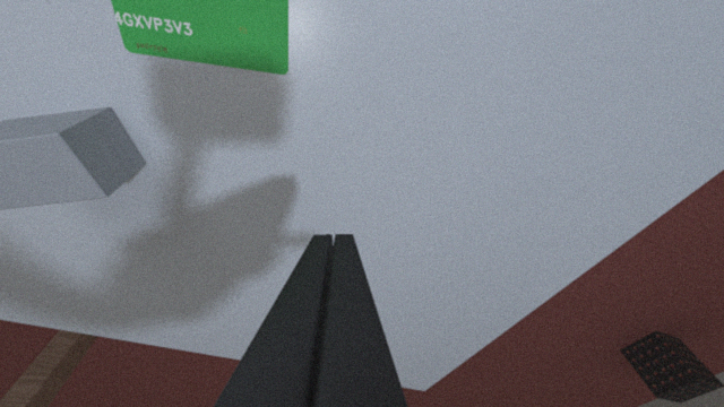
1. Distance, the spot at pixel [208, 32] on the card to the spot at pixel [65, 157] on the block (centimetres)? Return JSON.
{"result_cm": 9.7}
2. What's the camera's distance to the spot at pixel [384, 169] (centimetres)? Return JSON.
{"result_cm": 20.8}
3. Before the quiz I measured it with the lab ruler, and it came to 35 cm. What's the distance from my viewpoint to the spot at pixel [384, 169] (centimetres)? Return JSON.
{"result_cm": 35}
